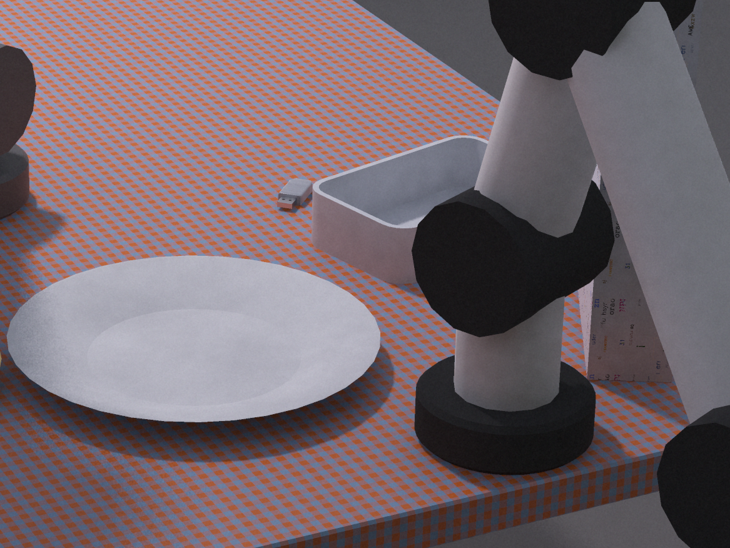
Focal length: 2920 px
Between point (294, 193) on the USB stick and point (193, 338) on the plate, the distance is 0.25m.
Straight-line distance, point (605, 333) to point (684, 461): 0.35m.
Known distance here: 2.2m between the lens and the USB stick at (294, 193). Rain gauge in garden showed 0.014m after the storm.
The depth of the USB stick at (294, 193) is 2.2m.
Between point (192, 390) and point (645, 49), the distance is 0.42m.
